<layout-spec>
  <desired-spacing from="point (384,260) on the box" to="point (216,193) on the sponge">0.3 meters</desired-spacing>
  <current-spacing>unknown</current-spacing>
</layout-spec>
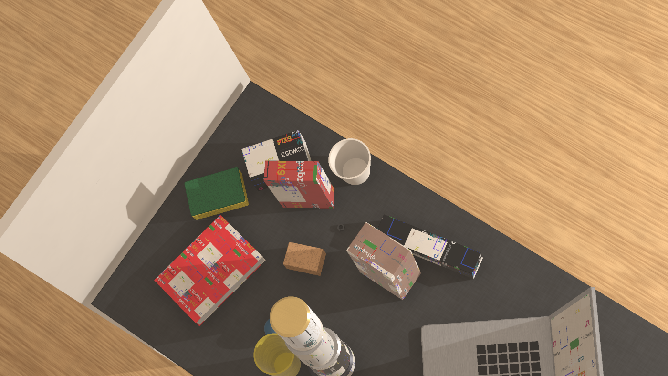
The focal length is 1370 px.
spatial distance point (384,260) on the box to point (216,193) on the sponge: 0.41 meters
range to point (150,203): 2.69 meters
